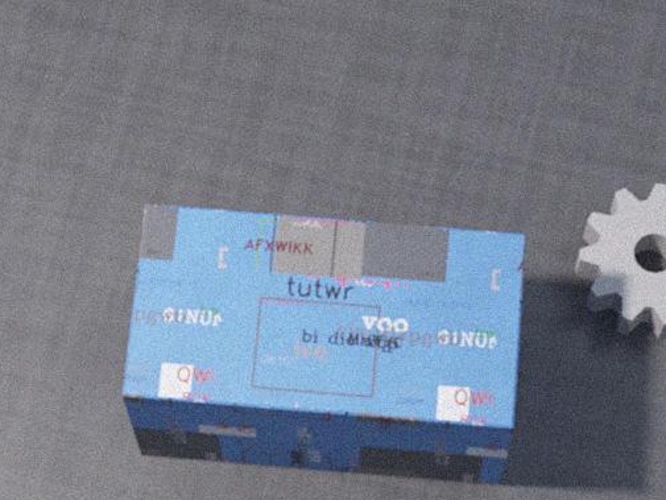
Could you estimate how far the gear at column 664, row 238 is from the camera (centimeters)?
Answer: Approximately 90.1cm.
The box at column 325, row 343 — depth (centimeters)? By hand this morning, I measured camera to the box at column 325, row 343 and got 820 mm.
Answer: 82cm.
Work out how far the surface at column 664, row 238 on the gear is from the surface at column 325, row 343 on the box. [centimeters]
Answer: Approximately 14.8cm.
